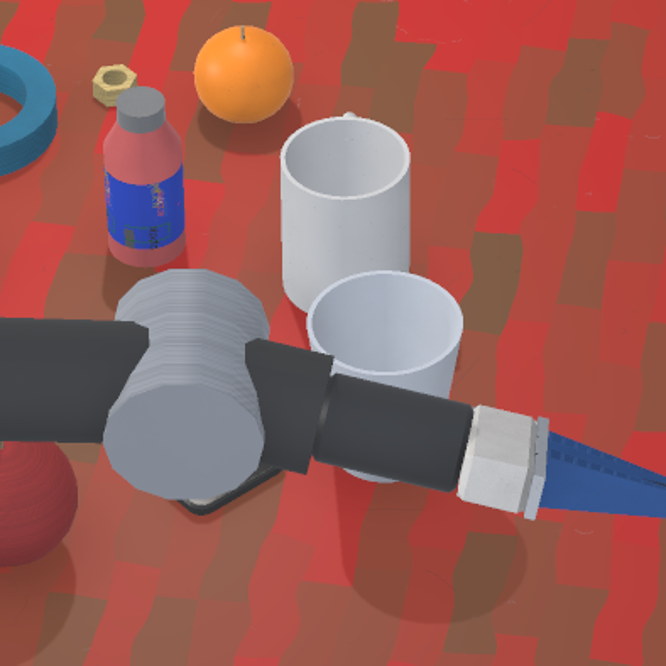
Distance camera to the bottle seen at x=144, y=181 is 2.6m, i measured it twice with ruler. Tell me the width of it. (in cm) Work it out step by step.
Distance from the camera ≈ 260.0 cm (given)
Edges: (106, 178), (182, 174)
Span in pixels = √((182 - 106)² + (178 - 174)²) = 76 px
Focal length ≈ 4200 px
Physical span = distance from the camera · span in pixels / focal length = 260.0 · 76 / 4200 = 4.7 cm
